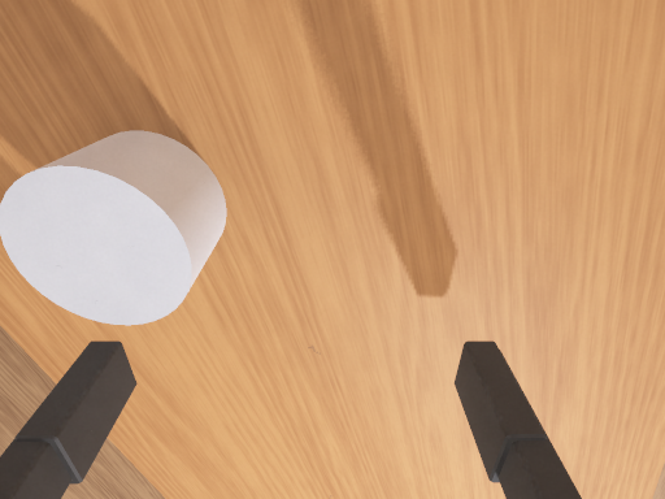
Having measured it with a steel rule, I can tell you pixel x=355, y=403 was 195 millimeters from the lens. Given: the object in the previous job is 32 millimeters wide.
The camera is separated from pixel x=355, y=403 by 195 millimeters.
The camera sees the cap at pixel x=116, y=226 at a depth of 100 millimeters.
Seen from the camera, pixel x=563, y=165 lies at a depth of 127 millimeters.
